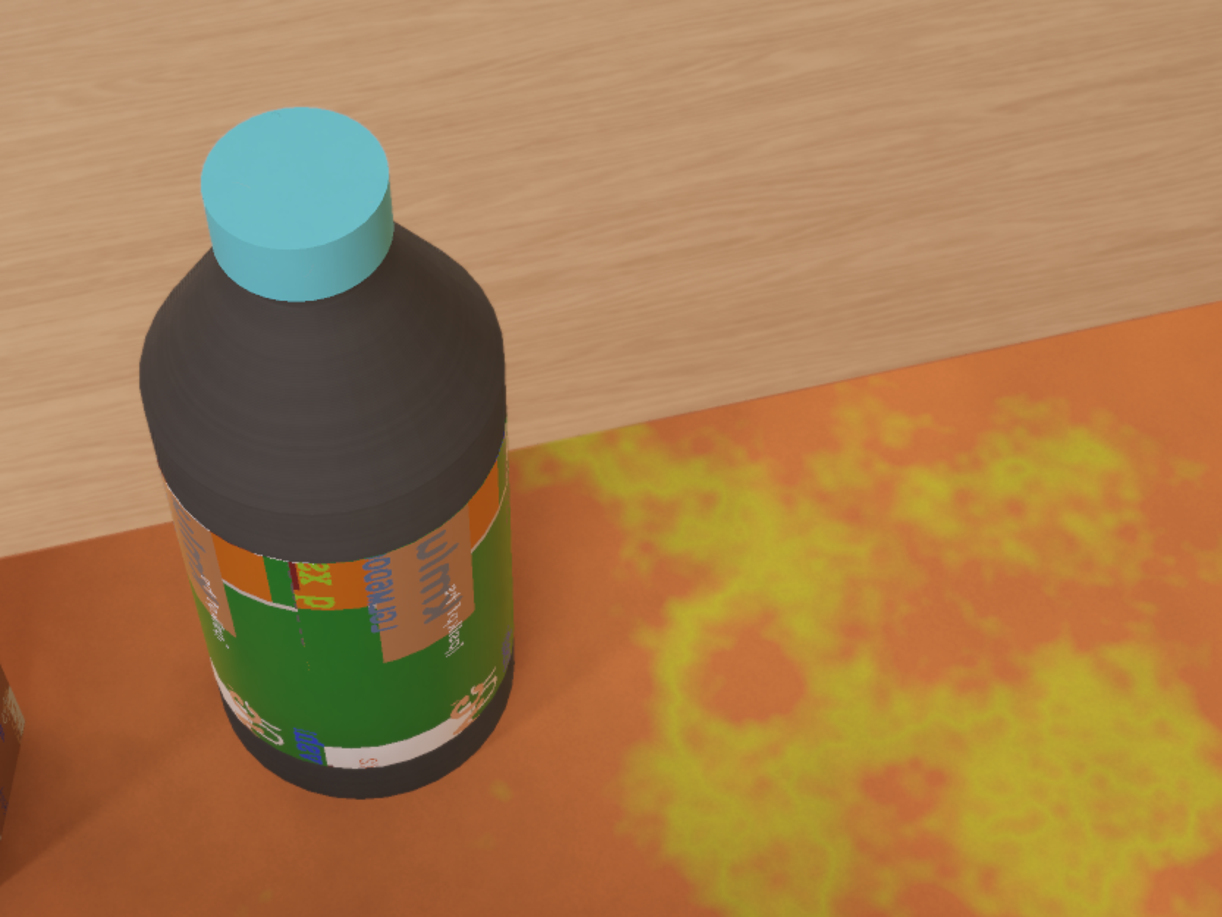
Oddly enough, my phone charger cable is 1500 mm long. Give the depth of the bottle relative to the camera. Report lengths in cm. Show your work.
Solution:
Actual size: about 6.2 cm
Edge pixels: (157, 460), (506, 445)
Size in the image = sqrt((506 - 157)^2 + (460 - 445)^2) = 349 px
Focal length: about 2190 px
Distance from the camera = focal length * actual size / size in the image = 2190 * 6.2 / 349 = 38.9 cm
